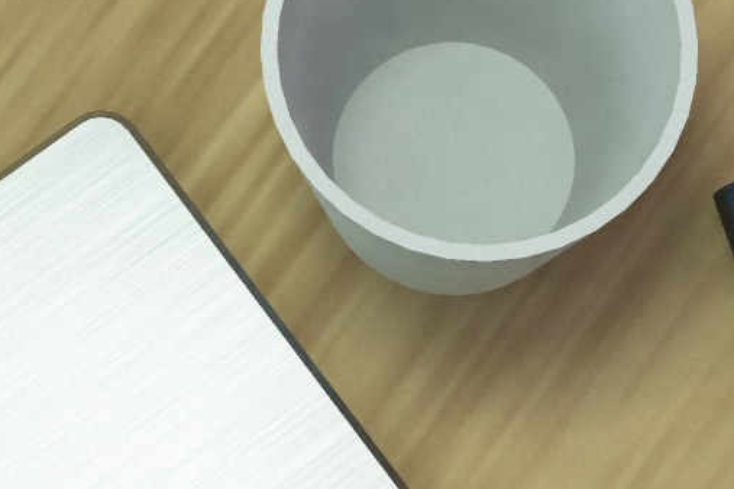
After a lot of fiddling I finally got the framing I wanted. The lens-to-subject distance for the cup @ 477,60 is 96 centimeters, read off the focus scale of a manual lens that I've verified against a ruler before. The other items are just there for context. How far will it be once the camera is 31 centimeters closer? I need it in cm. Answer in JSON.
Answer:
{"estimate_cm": 65}
